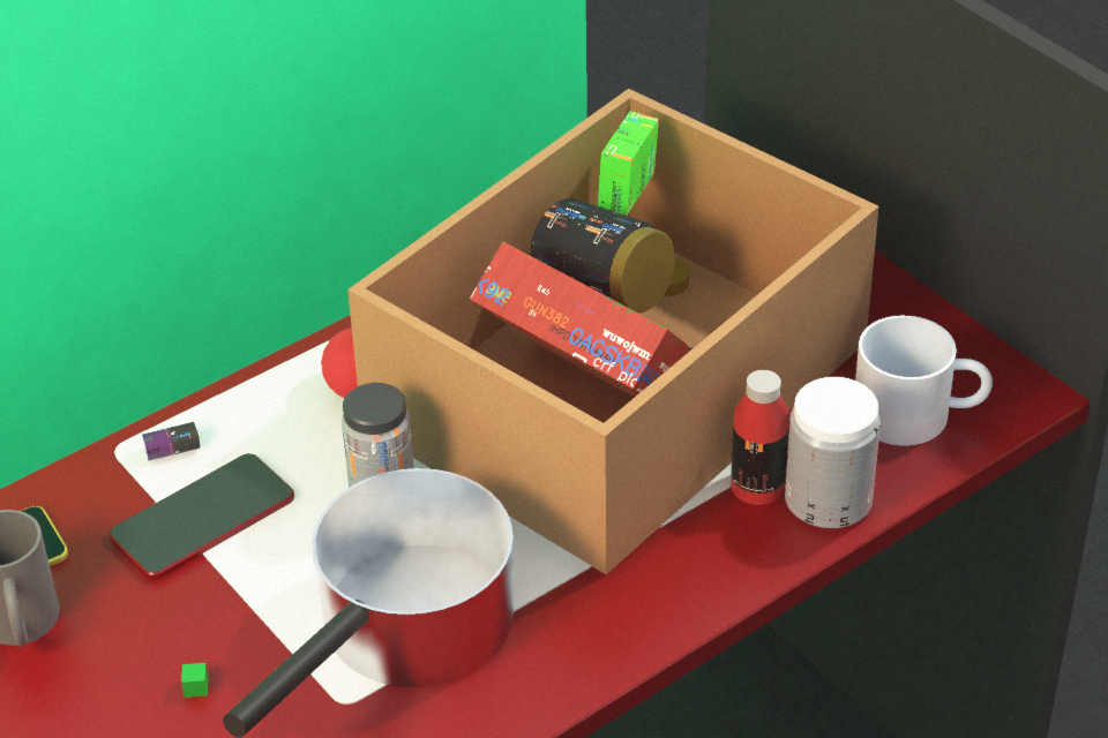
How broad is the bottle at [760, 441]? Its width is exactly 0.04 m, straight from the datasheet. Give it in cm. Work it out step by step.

True size ~ 4.0 cm (from the question)
Answer: 4.0 cm
